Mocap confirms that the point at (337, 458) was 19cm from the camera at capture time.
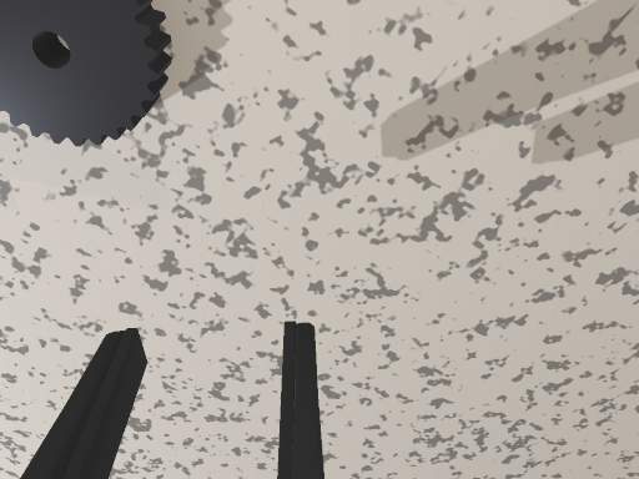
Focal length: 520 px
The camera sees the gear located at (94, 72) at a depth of 9.8cm.
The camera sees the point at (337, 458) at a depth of 19cm.
